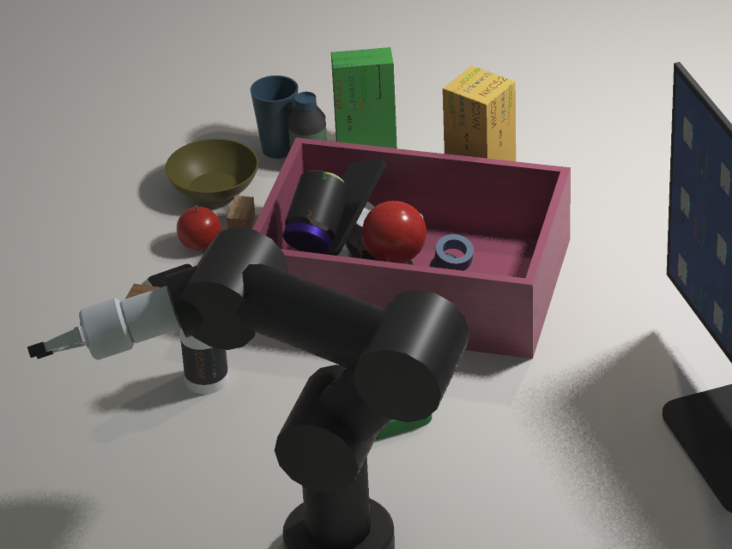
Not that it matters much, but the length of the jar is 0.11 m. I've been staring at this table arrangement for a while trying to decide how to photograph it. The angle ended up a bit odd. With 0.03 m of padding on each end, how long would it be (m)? Going by the figure you gave, it's 0.17 m.
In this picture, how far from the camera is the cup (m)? The depth is 3.74 m.
